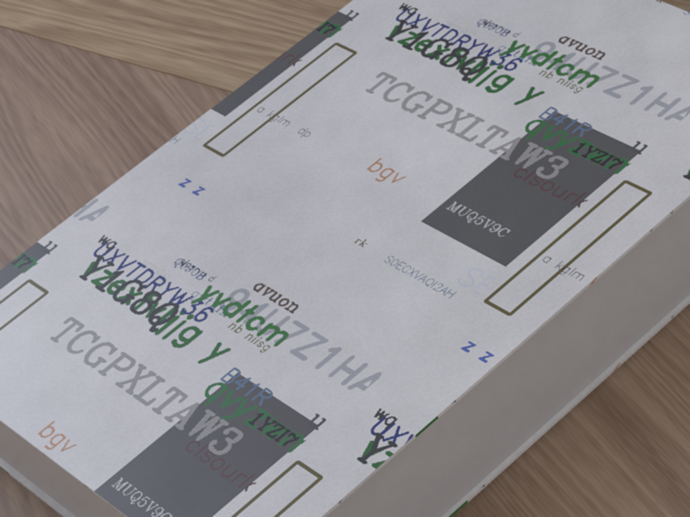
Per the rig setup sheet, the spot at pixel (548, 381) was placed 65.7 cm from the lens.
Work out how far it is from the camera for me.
Depth: 65.7 cm.

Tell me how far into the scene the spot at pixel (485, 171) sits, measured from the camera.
That's 69.7 cm.

